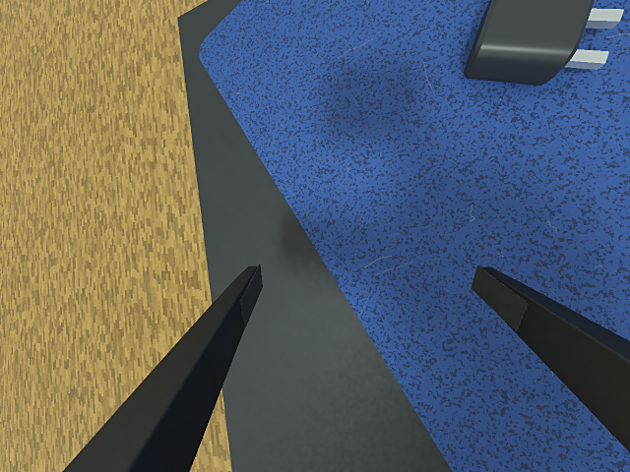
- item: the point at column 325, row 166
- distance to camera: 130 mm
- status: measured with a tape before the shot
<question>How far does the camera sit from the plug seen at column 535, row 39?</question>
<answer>Around 89 mm.</answer>
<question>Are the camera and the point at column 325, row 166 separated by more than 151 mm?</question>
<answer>No.</answer>
